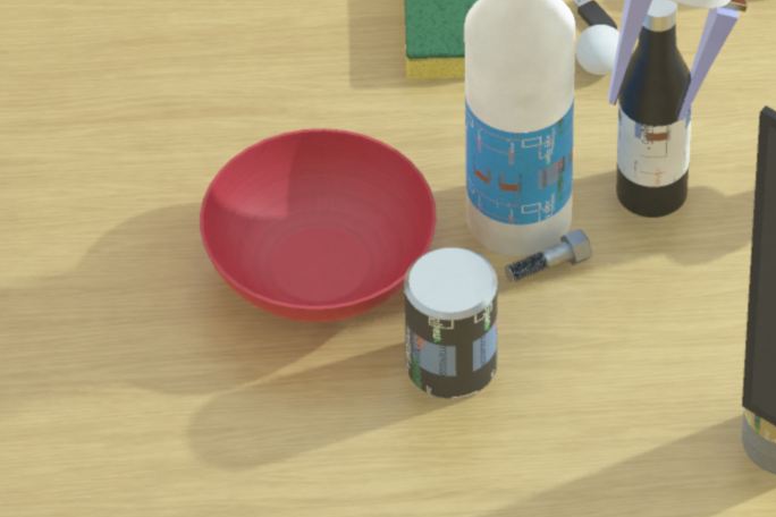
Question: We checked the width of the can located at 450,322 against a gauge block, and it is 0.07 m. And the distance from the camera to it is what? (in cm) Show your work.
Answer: Real span ≈ 7.0 cm, as given
Opposite edges: (405, 323), (497, 323)
Span in pixels = 497 − 405 = 92 px
Focal length ≈ 4810 px
Distance from the camera = focal length × real span ÷ span in pixels = 4810 × 7.0 ÷ 92 = 366.0 cm
